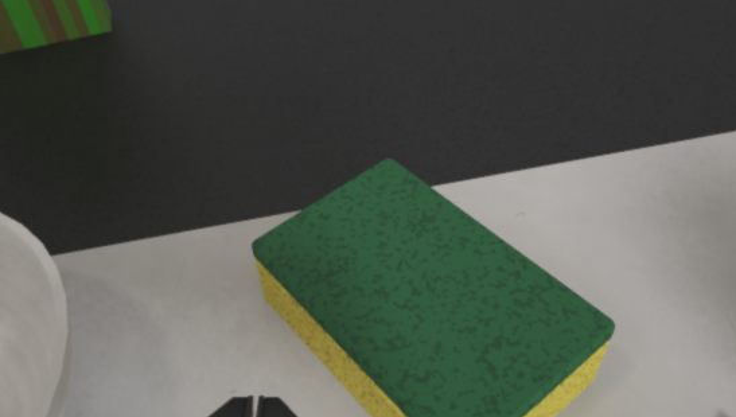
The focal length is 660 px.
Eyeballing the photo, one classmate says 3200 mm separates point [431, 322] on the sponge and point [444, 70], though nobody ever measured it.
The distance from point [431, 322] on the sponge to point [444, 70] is 1523 mm.
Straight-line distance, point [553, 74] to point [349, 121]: 507 mm.
